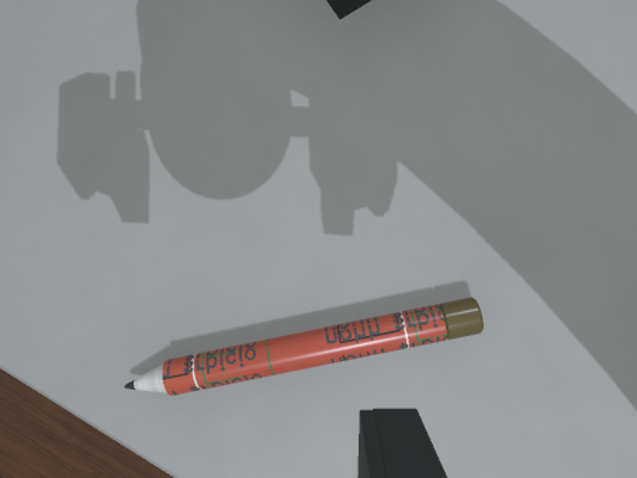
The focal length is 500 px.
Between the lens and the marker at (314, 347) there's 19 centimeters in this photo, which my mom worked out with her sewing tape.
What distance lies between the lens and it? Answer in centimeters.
19 cm.
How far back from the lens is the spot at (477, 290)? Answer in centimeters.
About 20.2 cm.
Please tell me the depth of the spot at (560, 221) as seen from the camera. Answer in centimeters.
About 20.4 cm.
